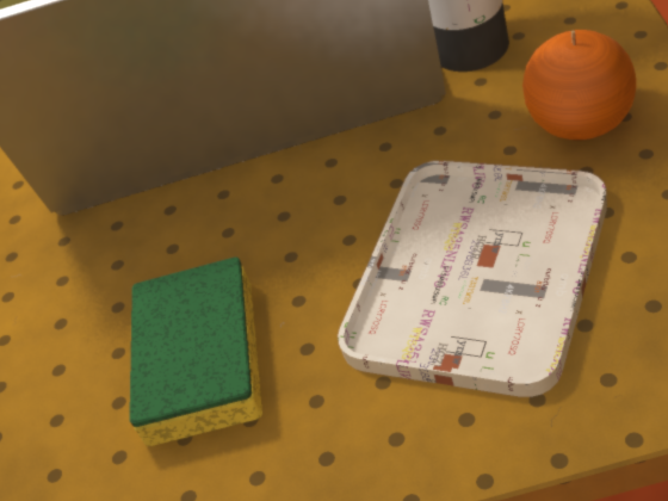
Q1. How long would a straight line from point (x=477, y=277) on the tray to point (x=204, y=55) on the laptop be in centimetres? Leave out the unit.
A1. 23.1

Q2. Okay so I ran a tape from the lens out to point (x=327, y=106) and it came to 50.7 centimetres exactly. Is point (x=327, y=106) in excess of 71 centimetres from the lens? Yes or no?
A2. no

